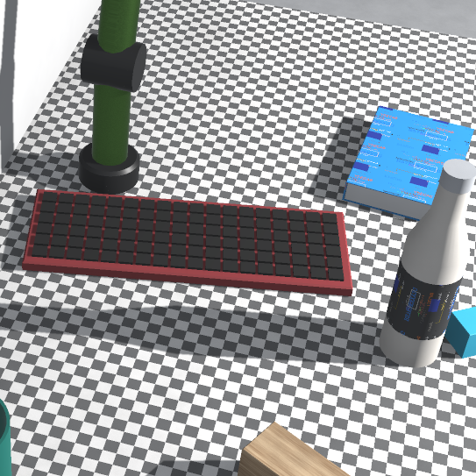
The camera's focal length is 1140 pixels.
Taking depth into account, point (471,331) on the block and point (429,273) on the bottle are 4.5 inches apart.
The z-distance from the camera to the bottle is 42.4 inches.
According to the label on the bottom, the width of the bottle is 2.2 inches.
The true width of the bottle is 2.2 inches.
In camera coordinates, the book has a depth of 51.3 inches.
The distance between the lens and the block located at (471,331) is 42.8 inches.
